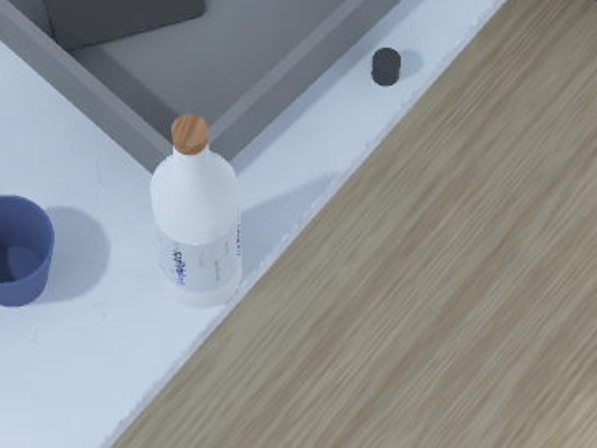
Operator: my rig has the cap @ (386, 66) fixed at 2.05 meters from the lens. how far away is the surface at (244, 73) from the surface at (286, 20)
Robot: I get 0.06 meters.
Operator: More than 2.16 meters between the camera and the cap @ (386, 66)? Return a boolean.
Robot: False
